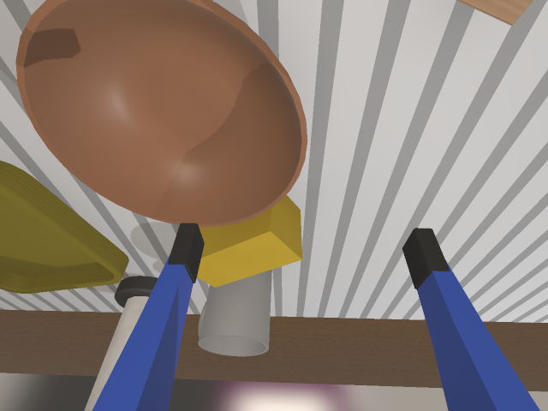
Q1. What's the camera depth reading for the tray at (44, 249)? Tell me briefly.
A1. About 323 millimeters from the camera.

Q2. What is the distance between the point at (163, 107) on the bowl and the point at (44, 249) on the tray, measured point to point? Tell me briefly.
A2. Around 260 millimeters, point to point.

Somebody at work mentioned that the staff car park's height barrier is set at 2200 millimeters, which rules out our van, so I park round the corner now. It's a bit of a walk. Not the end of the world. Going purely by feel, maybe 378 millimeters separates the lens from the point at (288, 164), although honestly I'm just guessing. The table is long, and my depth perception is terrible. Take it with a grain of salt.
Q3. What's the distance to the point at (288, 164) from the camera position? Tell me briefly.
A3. Roughly 173 millimeters from the viewpoint.

